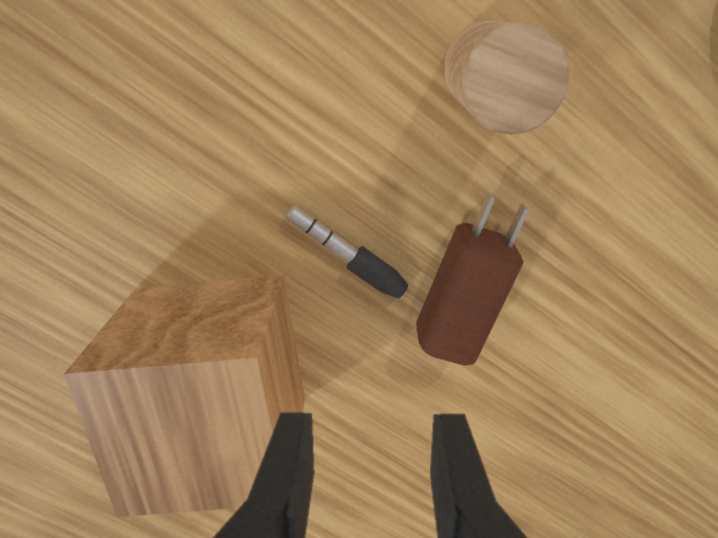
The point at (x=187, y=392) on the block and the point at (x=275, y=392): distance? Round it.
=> Around 0.03 m.
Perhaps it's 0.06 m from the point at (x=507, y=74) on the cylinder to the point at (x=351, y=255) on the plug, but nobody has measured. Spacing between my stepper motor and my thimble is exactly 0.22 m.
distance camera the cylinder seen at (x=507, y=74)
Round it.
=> 0.16 m.
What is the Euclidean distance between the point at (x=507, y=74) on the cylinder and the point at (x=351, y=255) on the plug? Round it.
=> Roughly 0.09 m in a straight line.
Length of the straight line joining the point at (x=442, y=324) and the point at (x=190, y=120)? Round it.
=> roughly 0.11 m
